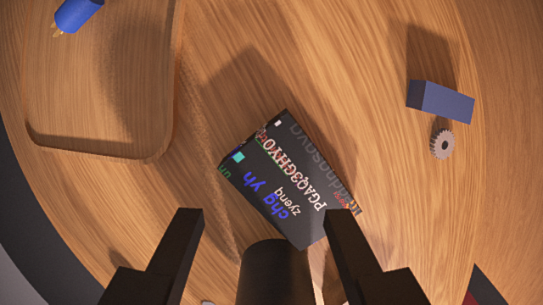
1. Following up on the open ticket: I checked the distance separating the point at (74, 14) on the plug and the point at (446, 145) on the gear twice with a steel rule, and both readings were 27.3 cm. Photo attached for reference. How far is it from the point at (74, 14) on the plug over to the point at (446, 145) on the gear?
27.3 cm
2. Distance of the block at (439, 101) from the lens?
Approx. 10.8 cm
